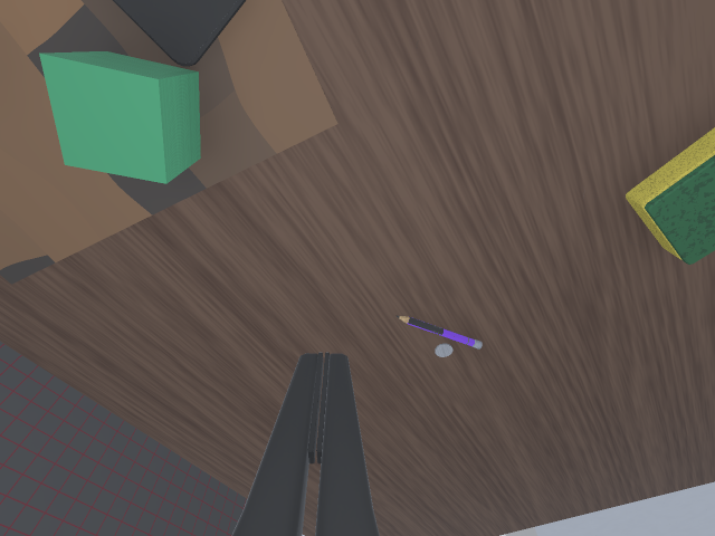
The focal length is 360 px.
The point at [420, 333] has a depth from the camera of 0.356 m.
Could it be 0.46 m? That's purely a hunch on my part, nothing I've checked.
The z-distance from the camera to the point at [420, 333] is 0.356 m.
